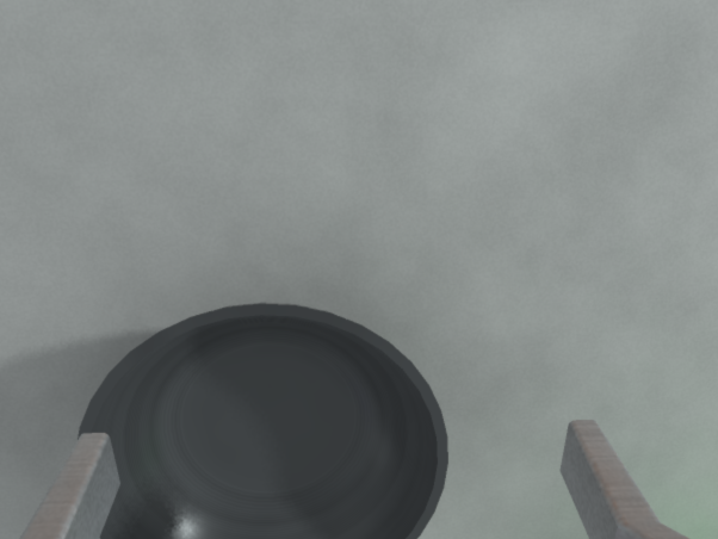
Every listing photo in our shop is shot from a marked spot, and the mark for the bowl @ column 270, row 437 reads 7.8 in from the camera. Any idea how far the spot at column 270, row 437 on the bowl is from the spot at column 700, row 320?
about 5.4 in
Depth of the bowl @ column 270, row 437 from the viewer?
7.8 in
